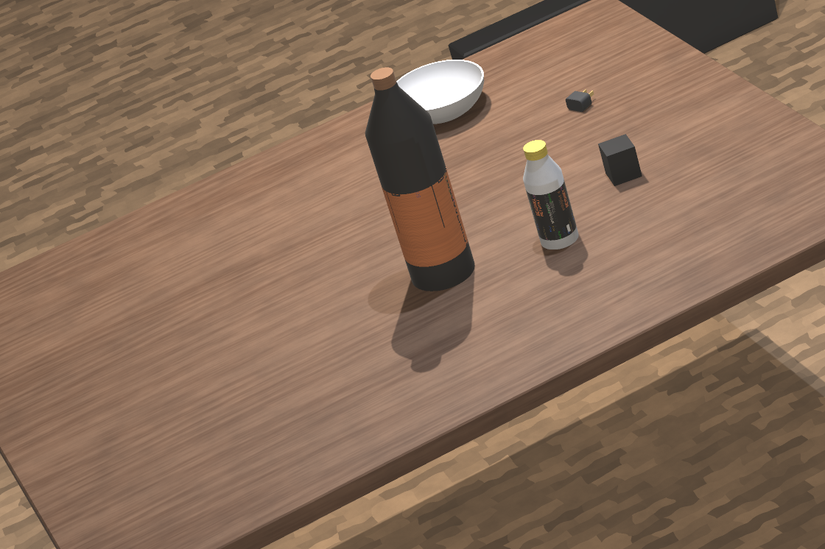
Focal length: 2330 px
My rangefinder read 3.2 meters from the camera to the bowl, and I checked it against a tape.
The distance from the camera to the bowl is 3.2 meters.
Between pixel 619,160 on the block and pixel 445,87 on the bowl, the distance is 0.4 meters.
